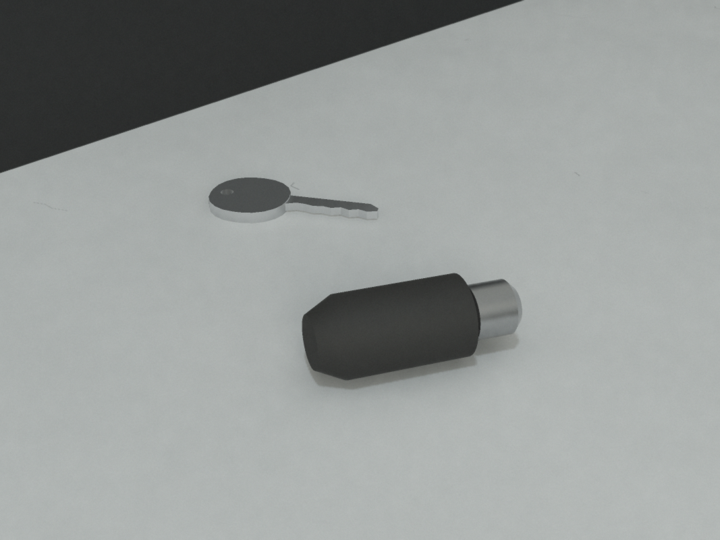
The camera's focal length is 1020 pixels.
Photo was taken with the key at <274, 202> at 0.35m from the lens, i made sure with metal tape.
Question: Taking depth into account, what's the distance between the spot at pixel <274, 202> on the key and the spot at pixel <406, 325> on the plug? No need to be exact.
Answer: roughly 0.11m

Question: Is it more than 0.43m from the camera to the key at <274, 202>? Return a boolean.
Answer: false

